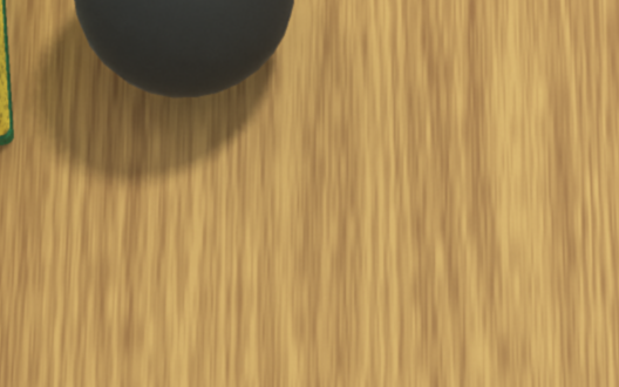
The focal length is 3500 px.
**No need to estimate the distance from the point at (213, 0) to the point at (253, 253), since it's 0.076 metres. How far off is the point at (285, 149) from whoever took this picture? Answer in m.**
1.002 meters

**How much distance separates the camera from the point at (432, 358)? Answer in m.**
0.97 meters

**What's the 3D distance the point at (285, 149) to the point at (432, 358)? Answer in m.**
0.078 meters

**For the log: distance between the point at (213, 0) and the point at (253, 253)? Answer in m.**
0.076 meters

